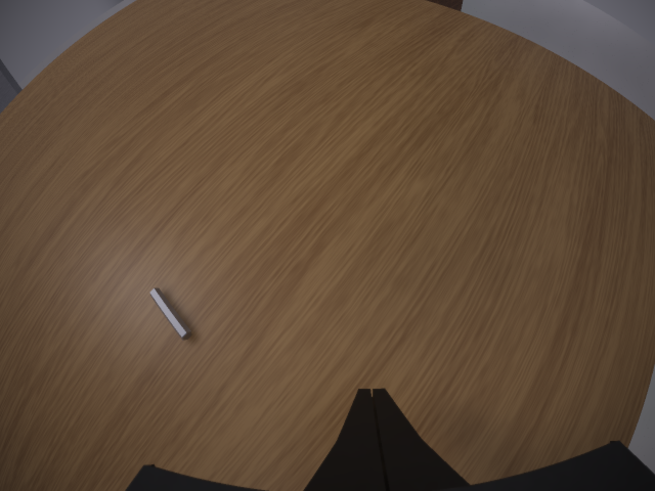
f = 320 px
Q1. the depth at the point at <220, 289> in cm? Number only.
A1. 17.1

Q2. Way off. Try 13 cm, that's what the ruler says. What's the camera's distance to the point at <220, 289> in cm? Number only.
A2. 13

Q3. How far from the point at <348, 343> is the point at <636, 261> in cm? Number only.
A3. 16.5

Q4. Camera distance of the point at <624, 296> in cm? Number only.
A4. 10.9

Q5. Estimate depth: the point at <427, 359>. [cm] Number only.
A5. 11.1

